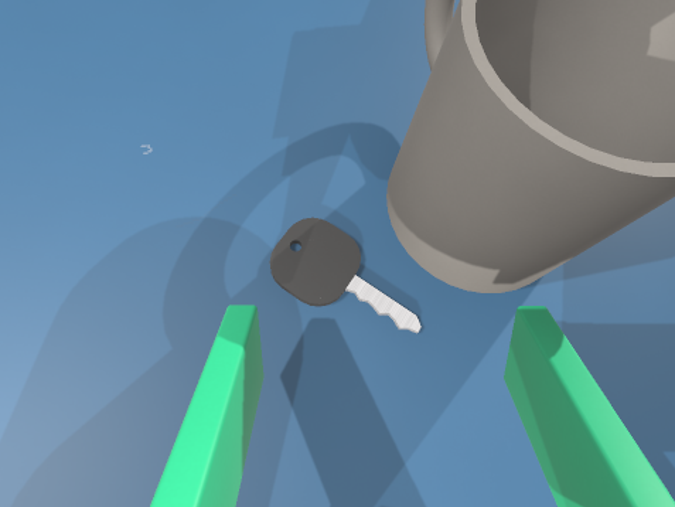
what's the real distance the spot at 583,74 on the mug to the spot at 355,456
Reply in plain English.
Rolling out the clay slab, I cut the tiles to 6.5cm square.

It's about 13.1cm.

